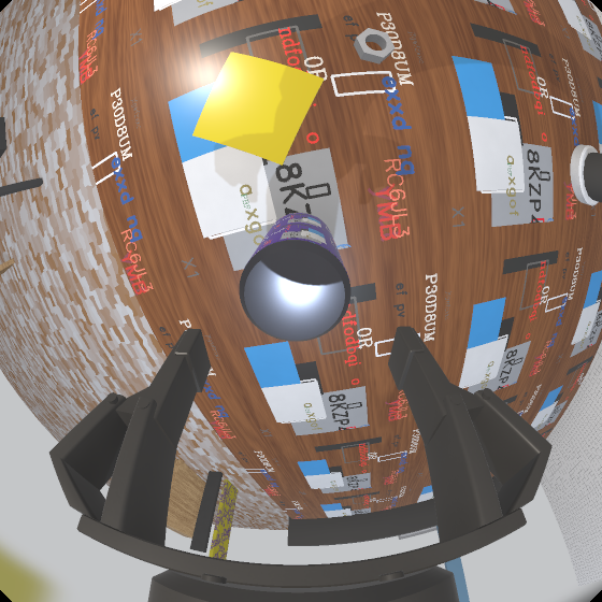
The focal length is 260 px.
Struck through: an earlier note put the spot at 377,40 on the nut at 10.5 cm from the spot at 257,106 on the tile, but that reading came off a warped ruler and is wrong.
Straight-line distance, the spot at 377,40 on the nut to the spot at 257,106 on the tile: 13.9 cm.
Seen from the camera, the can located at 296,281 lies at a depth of 14.2 cm.
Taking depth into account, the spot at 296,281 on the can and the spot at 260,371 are 22.4 cm apart.
